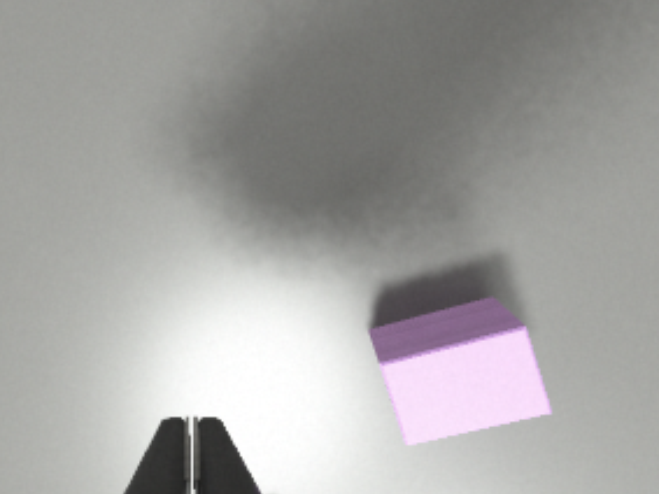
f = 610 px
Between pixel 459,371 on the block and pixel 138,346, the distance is 0.11 m.
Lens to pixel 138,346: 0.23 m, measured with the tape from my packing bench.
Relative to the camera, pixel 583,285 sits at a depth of 0.23 m.
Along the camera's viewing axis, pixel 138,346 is 0.23 m out.
